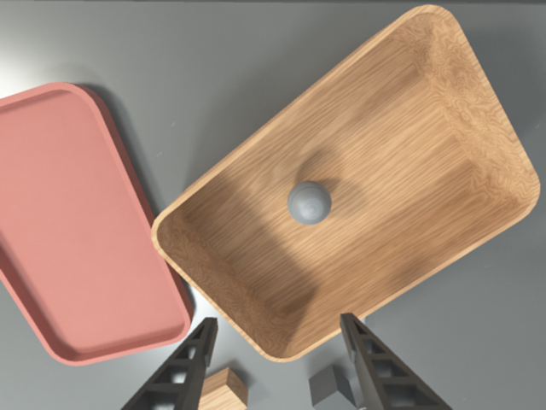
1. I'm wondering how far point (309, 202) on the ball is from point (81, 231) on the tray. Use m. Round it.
Estimated: 0.23 meters.
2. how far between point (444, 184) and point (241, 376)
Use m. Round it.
~0.31 meters
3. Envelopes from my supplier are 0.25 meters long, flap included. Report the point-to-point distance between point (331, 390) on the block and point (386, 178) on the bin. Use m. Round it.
The distance is about 0.24 meters.
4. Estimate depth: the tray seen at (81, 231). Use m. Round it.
That's 0.29 meters.
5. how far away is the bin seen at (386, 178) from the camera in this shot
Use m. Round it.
Around 0.28 meters.
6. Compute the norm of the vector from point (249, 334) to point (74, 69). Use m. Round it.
approx 0.27 meters
